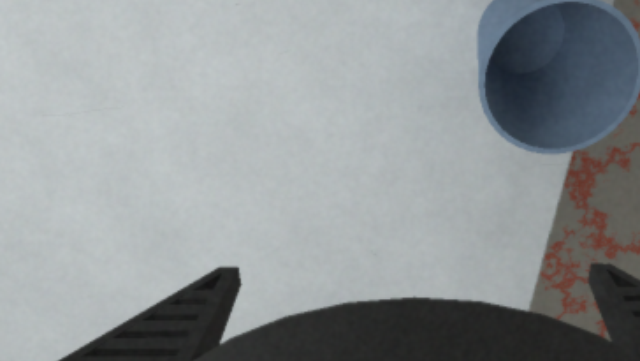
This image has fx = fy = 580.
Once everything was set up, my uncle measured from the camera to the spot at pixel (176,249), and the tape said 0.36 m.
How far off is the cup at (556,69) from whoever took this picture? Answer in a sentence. The z-distance from the camera to the cup at (556,69) is 0.269 m.
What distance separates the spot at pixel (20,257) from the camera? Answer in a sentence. The spot at pixel (20,257) is at a depth of 0.374 m.
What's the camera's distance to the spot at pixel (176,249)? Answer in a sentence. The z-distance from the camera to the spot at pixel (176,249) is 0.36 m.
